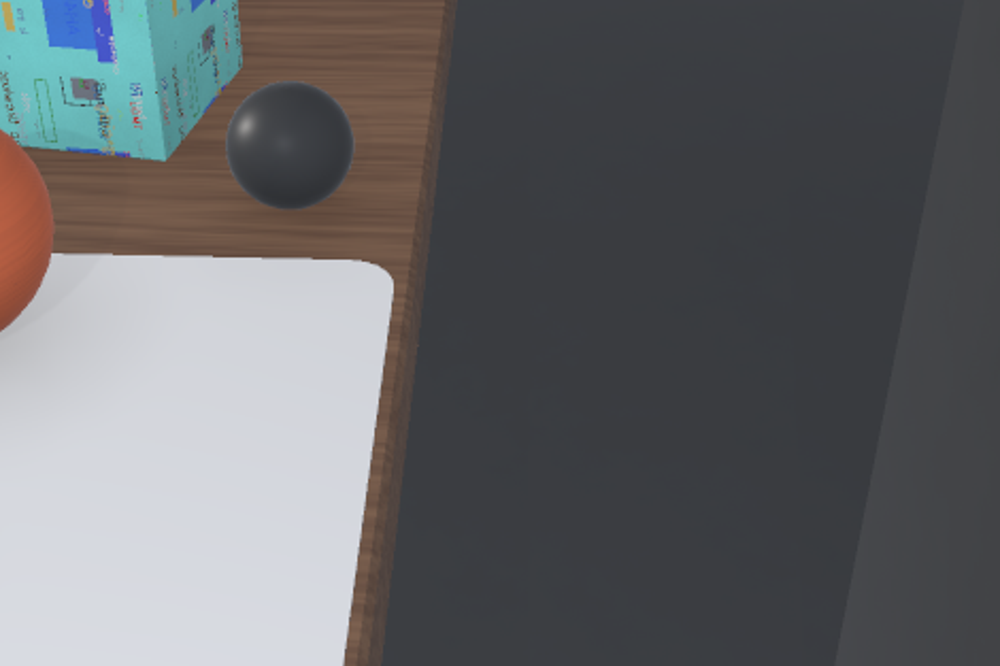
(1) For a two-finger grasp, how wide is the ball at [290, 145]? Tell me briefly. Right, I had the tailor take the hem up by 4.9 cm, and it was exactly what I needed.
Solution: The ball at [290, 145] has a width of 3.8 cm.
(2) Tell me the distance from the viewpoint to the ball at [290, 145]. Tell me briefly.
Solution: The ball at [290, 145] sits 40.9 cm from the camera.
